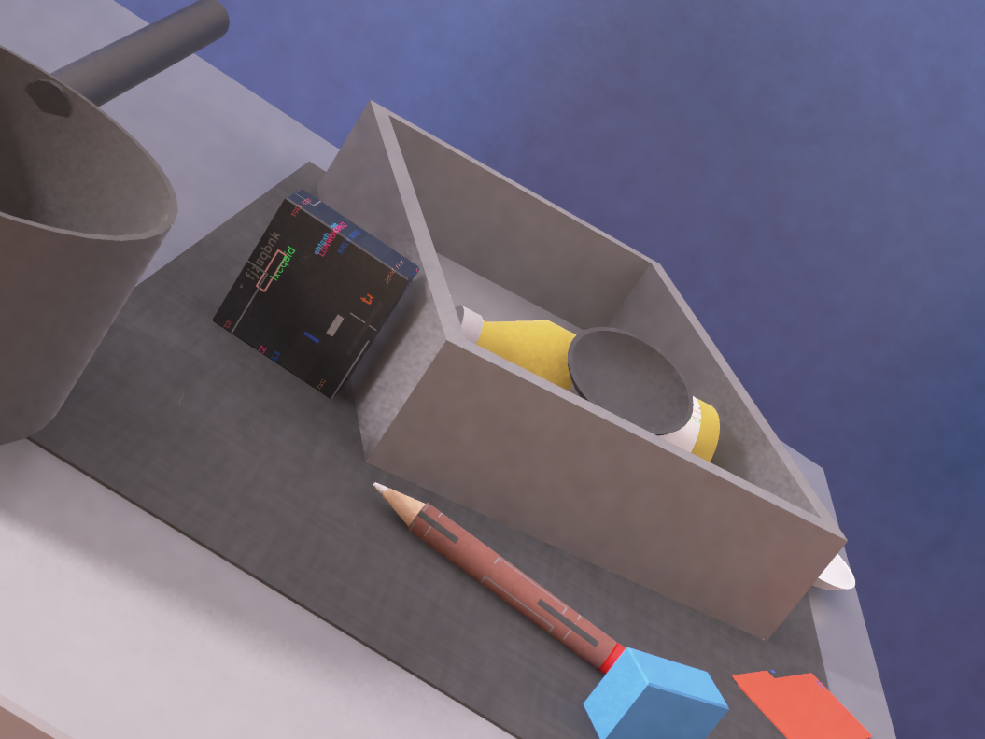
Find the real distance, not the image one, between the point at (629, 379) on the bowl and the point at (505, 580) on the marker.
Around 220 mm.
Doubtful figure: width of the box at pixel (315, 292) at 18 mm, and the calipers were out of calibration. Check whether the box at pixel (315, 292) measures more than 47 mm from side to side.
Yes.
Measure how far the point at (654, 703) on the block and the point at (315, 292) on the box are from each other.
Around 269 mm.
